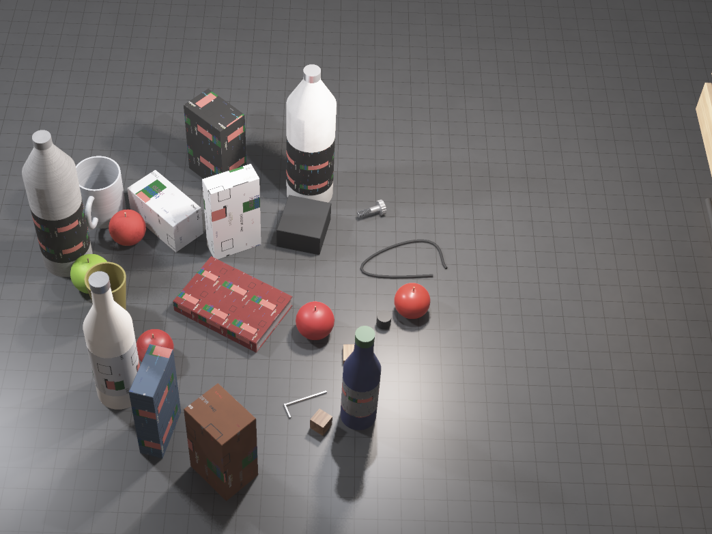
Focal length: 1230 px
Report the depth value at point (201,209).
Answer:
7.3 ft
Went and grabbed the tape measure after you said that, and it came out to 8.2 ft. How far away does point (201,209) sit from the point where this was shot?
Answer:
8.2 ft
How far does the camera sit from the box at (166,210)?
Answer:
8.2 ft
